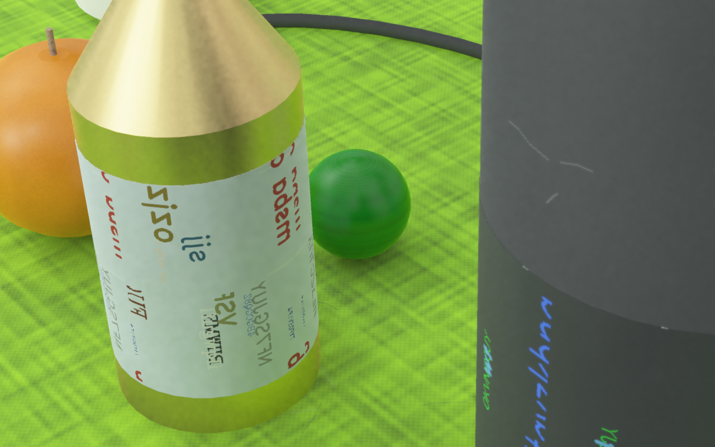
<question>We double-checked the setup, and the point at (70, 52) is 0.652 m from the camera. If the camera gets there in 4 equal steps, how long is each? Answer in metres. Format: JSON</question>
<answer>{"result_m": 0.163}</answer>
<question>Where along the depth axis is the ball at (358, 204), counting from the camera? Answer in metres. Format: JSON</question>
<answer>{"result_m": 0.631}</answer>
